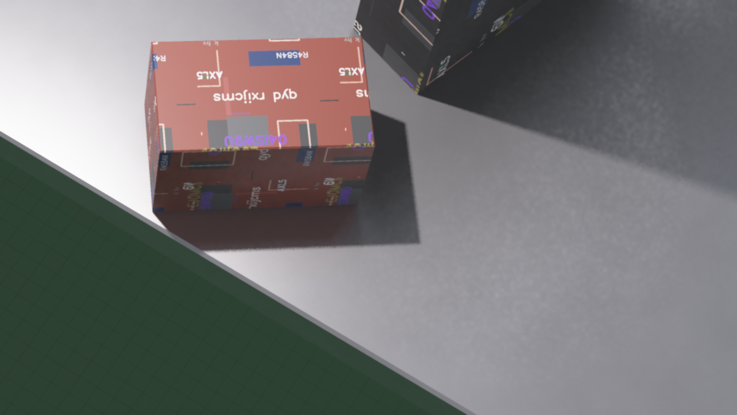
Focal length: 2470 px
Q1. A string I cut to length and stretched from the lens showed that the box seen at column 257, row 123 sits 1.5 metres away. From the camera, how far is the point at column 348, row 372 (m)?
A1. Roughly 2.65 metres.

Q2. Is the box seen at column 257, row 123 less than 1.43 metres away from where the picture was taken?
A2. No.

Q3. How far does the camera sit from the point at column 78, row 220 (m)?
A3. Roughly 2.68 metres.

